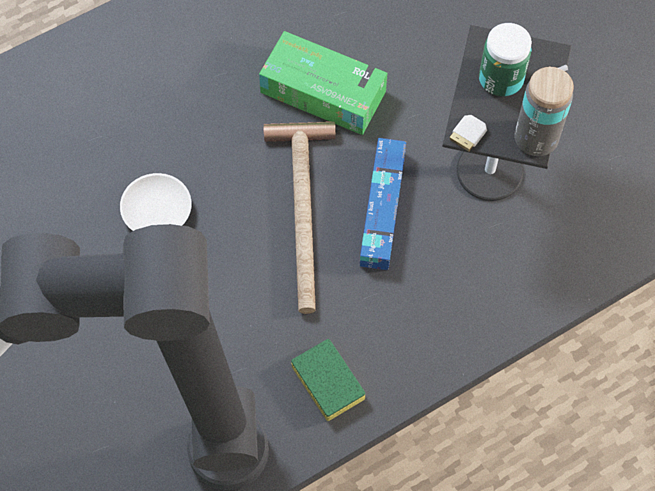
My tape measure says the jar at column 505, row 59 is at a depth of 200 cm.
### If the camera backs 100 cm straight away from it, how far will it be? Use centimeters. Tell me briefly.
That would be 300 cm.

